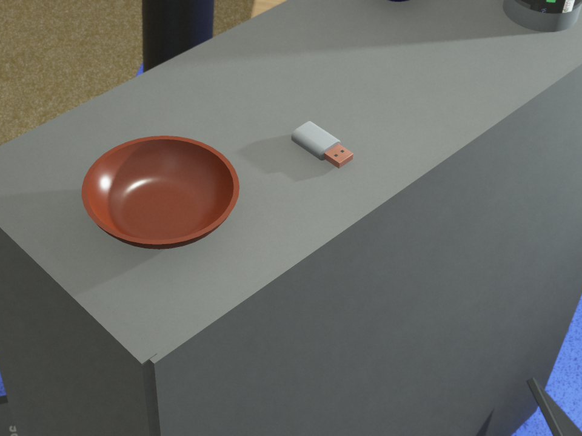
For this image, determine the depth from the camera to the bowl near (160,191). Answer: 21.4 in.
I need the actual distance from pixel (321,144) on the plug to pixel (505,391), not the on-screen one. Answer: 20 in.
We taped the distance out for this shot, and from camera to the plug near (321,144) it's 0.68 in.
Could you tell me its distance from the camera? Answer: About 22.4 in, going by the photo. Is 0.68 in a typo?
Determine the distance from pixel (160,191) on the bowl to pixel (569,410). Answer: 29.8 in.
